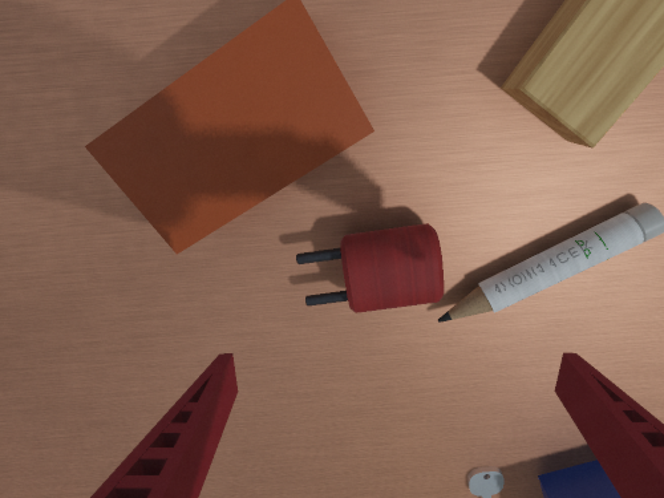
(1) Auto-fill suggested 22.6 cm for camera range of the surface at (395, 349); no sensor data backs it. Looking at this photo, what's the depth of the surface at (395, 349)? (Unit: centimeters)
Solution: Approximately 19 cm.
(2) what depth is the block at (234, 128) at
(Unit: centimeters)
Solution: Approximately 12.8 cm.
